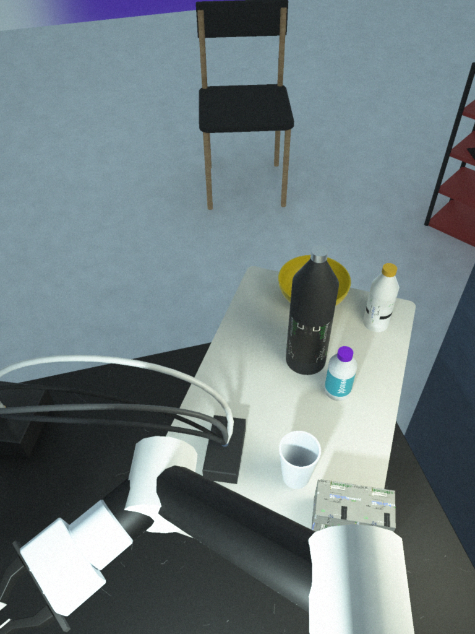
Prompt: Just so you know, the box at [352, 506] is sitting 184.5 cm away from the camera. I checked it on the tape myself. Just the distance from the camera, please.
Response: 184.5 cm

